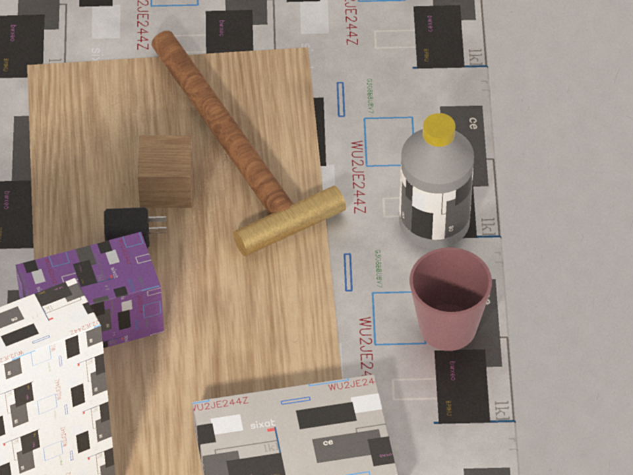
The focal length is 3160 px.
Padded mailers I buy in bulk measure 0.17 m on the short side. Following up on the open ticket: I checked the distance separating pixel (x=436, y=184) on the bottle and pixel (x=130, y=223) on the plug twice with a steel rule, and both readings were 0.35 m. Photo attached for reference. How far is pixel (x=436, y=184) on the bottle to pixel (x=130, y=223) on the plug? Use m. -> 0.35 m.
